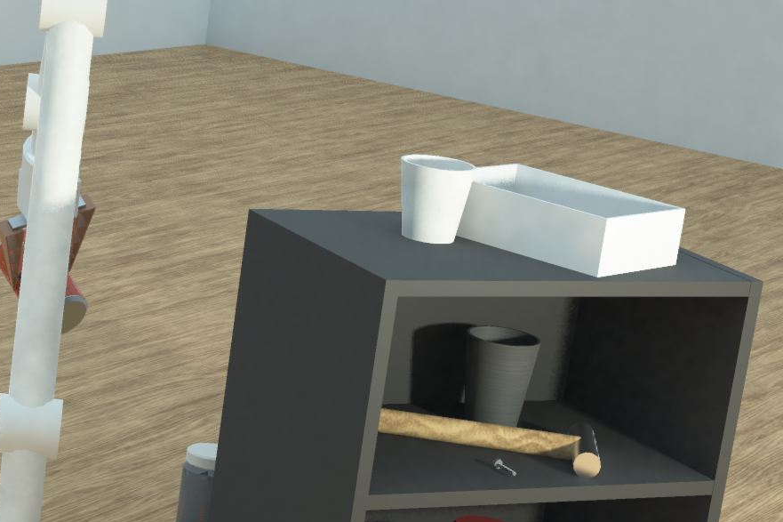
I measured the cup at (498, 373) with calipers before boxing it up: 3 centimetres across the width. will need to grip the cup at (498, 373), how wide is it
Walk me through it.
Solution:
Physical size ≈ 3.0 cm (your figure)
No estimate is needed, so the answer is 3.0 cm.
